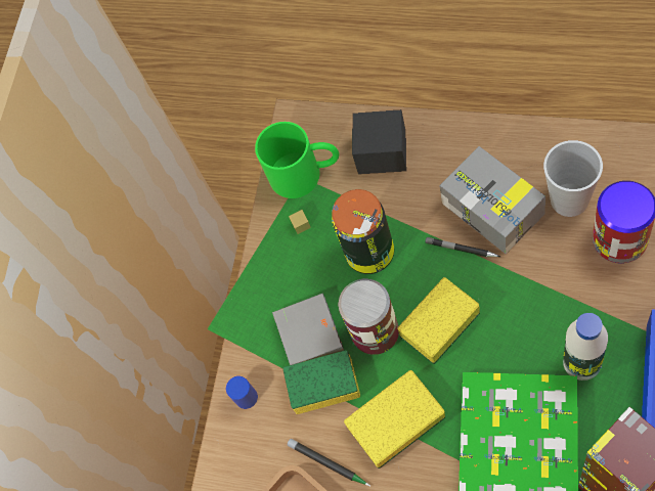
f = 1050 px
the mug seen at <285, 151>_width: 11 centimetres.
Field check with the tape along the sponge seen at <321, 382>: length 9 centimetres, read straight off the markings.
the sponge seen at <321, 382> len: 9 centimetres.
